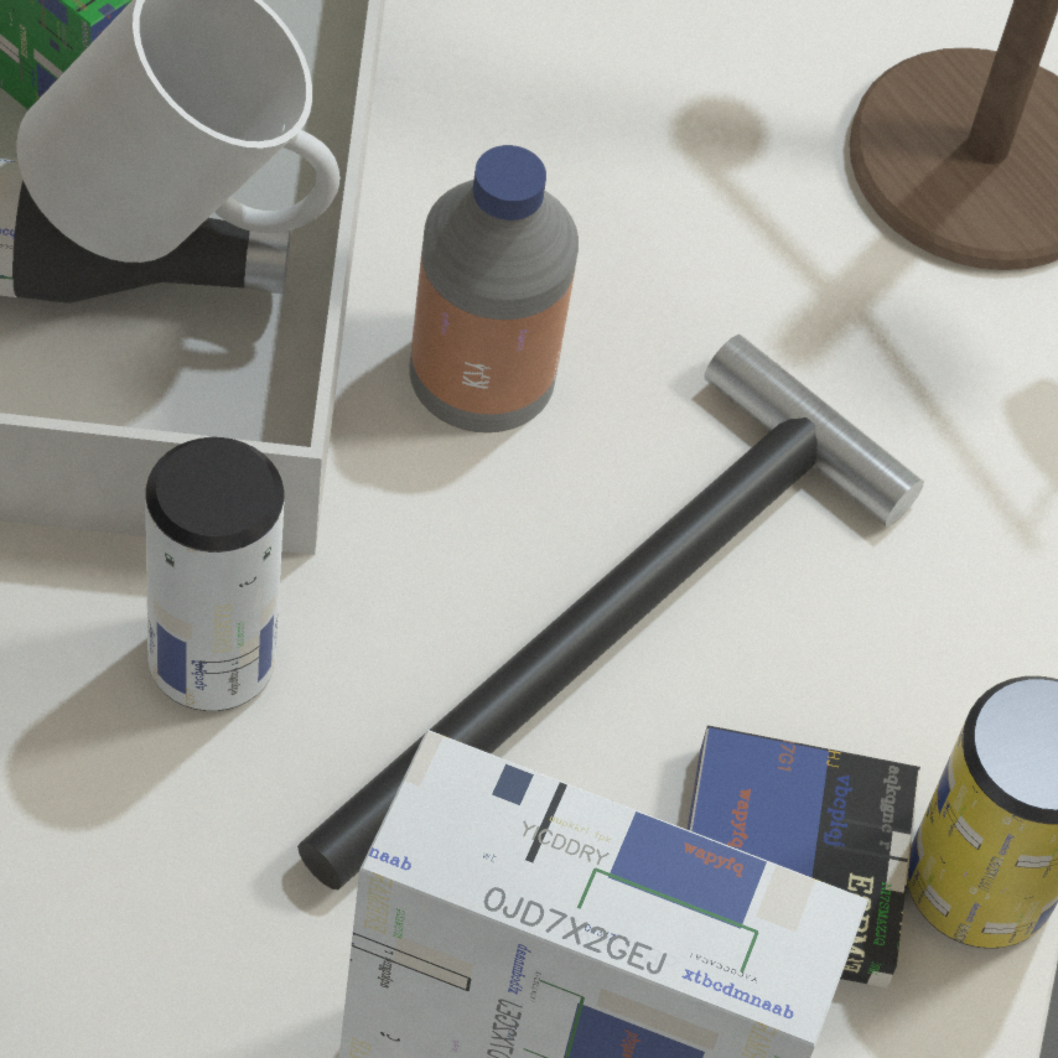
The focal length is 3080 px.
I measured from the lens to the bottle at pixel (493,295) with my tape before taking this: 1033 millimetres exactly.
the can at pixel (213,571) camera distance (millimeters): 945
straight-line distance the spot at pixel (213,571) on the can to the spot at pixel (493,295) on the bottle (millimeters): 148
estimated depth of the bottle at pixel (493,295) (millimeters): 1033
